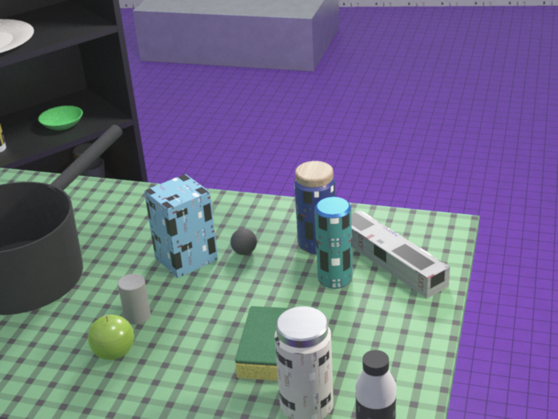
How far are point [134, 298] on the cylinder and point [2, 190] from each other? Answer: Around 33 cm.
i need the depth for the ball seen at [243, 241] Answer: The camera is 139.7 cm from the ball seen at [243, 241].
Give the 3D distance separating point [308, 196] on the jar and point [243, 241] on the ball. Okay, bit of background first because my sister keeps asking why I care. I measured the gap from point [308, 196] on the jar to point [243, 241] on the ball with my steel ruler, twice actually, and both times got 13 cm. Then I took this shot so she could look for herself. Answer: It's 13 cm.
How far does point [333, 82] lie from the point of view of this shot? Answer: It's 391.9 cm away.
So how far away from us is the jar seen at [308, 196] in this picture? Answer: That's 134.8 cm.
